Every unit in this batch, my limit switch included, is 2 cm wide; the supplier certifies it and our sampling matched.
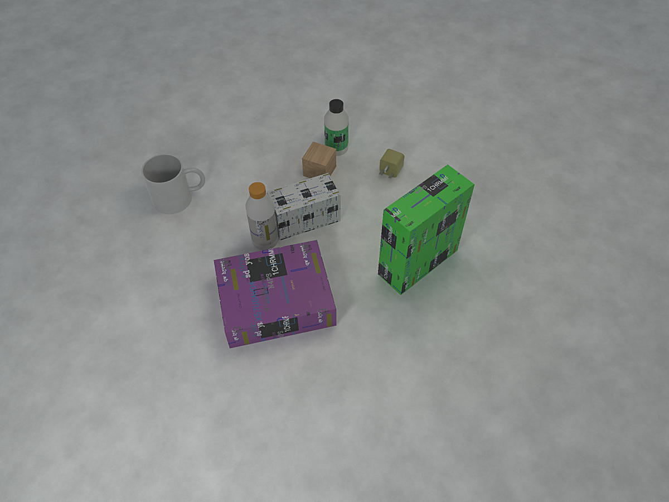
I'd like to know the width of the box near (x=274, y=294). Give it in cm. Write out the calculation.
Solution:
Distance from the camera ≈ 110.5 cm
Endpoints: (220, 304), (328, 282)
Apparent span = √((328 - 220)² + (304 - 282)²) = 110 px
Focal length ≈ 630 px
Physical span = distance from the camera · apparent span / focal length = 110.5 · 110 / 630 = 19.3 cm
